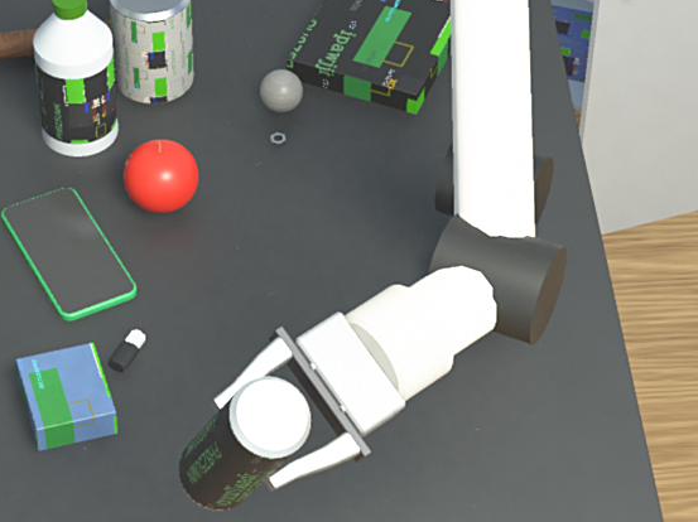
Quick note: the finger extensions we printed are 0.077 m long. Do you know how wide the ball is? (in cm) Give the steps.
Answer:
Distance ≈ 224.4 cm
Opposite edges: (260, 90), (302, 90)
Size in pixels = 302 − 260 = 42 px
Focal length ≈ 2440 px
True size = distance × size in pixels ÷ focal length = 224.4 × 42 ÷ 2440 = 3.9 cm
